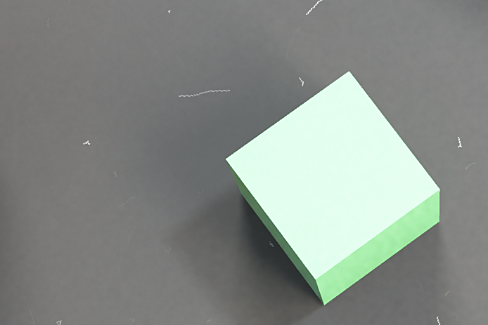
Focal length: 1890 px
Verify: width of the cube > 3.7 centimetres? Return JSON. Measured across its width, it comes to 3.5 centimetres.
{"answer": false}

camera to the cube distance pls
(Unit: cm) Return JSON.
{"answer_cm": 39.7}

